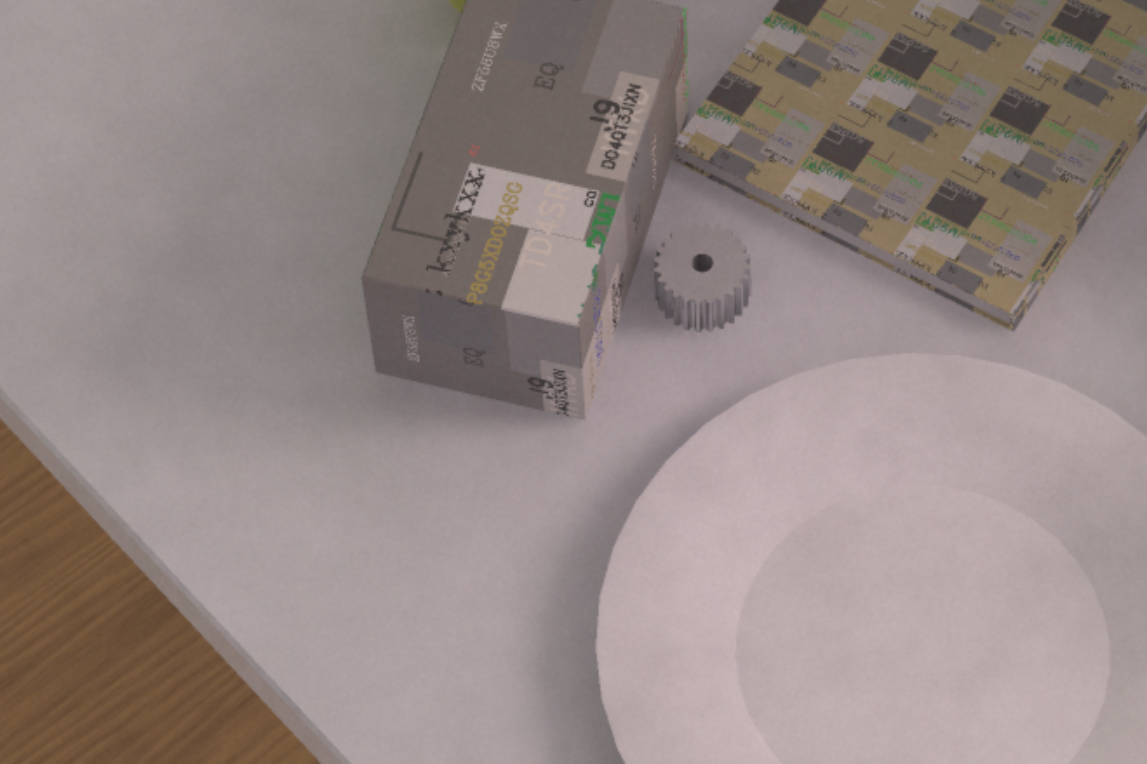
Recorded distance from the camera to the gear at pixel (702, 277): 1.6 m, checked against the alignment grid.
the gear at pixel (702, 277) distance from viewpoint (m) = 1.6
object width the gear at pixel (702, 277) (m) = 0.04
